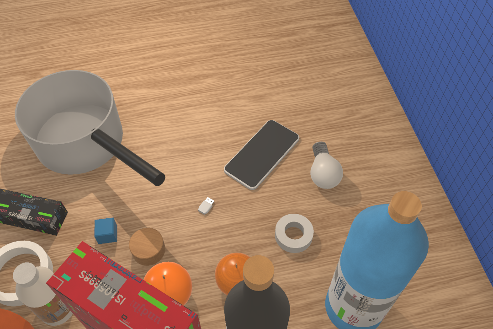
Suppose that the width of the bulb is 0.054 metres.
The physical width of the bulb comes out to 0.054 metres.
